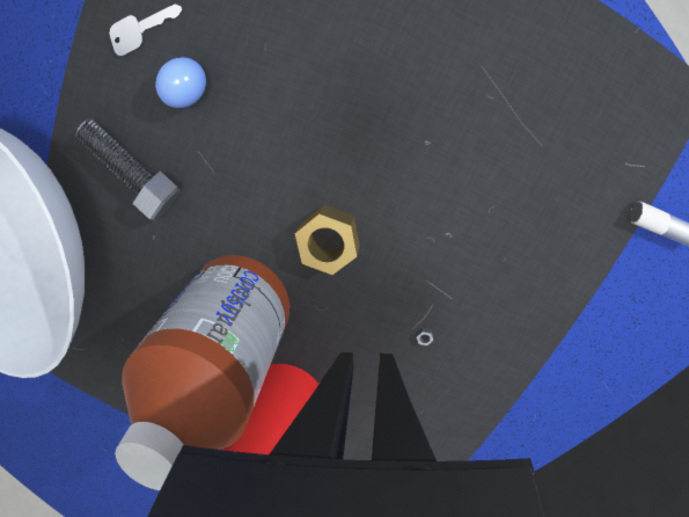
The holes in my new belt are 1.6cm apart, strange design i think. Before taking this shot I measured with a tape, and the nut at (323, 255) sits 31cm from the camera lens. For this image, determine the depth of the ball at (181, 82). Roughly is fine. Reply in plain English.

The distance from the camera to the ball at (181, 82) is 25cm.

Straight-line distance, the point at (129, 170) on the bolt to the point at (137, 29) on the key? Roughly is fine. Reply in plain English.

Measured point to point, the point at (129, 170) on the bolt and the point at (137, 29) on the key are 9cm apart.

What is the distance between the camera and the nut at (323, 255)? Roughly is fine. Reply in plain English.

The camera is separated from the nut at (323, 255) by 31cm.

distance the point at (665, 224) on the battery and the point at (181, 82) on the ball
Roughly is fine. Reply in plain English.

Measured point to point, the point at (665, 224) on the battery and the point at (181, 82) on the ball are 32cm apart.

